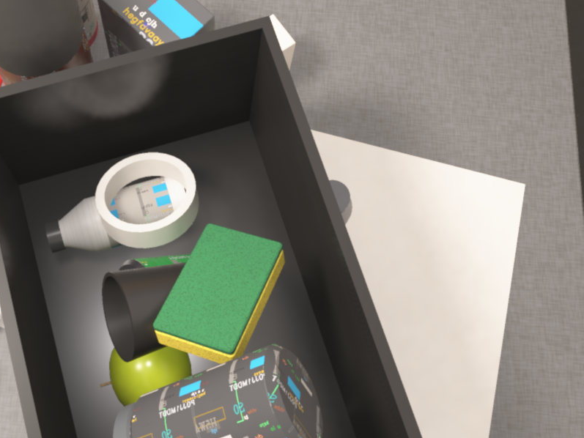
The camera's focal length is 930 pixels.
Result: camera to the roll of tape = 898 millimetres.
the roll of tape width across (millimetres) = 100
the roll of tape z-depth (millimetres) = 898
